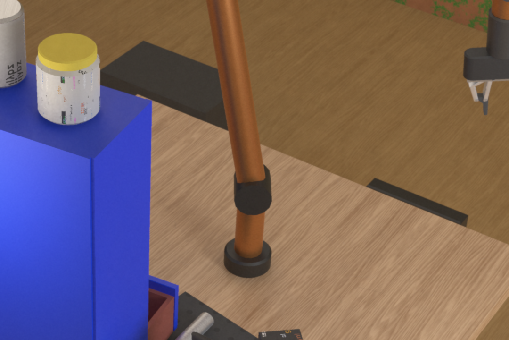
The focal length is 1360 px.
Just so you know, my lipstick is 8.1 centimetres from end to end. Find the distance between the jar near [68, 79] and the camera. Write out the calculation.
Actual span ≈ 8.3 cm
Edge pixels: (36, 79), (99, 79)
Span in the image = 99 - 36 = 63 px
Depth = focal length · actual span / span in the image = 1360 · 8.3 / 63 = 179.2 cm
